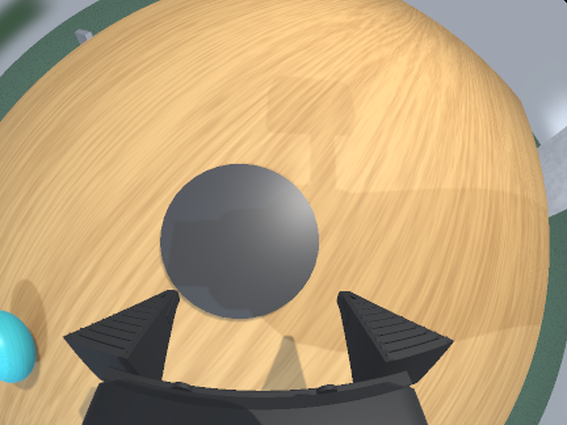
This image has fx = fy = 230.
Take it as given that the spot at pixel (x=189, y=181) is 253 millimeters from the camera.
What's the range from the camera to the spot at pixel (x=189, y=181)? 253 millimeters
